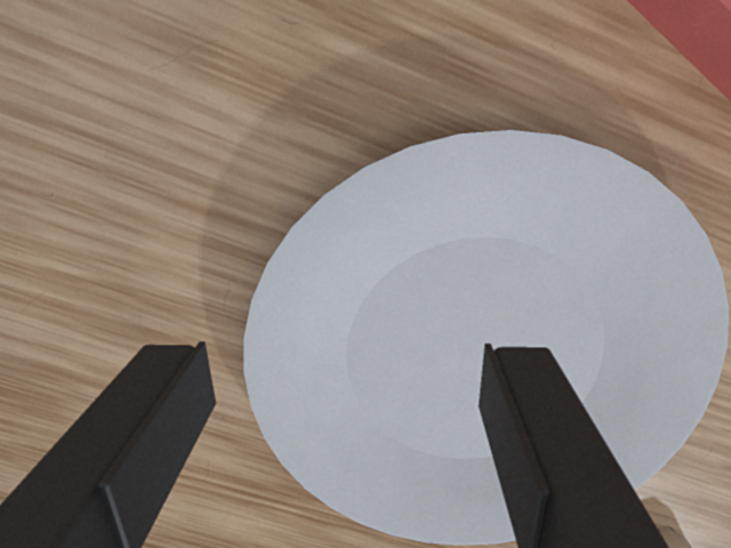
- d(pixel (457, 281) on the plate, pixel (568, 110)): 9.6 cm
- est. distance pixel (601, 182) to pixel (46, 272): 28.3 cm
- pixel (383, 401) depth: 26.9 cm
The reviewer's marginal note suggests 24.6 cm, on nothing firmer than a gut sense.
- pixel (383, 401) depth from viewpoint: 26.9 cm
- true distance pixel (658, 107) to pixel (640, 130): 1.2 cm
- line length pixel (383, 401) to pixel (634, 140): 18.8 cm
